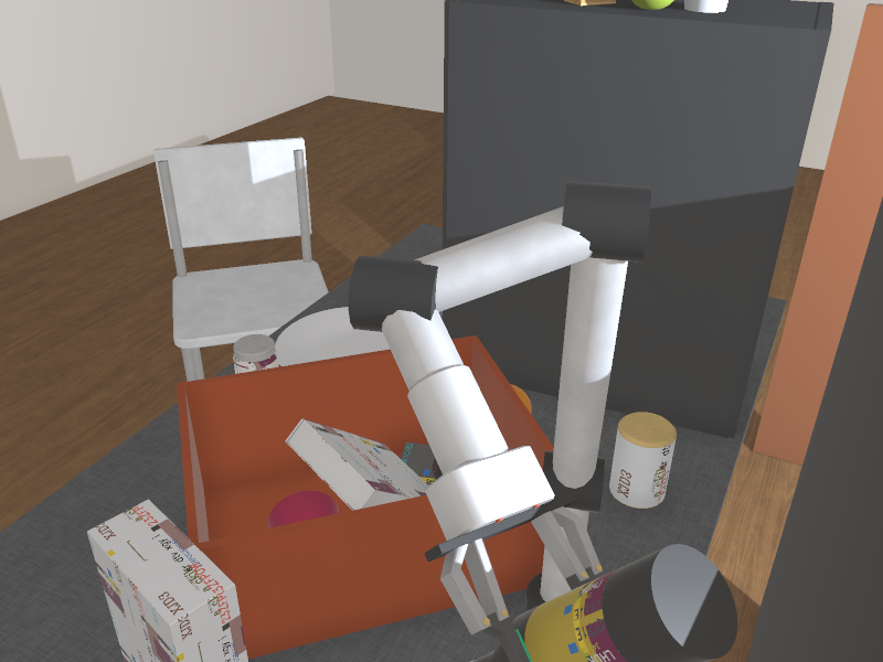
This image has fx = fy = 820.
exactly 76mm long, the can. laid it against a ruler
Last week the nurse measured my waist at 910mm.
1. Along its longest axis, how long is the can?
76mm
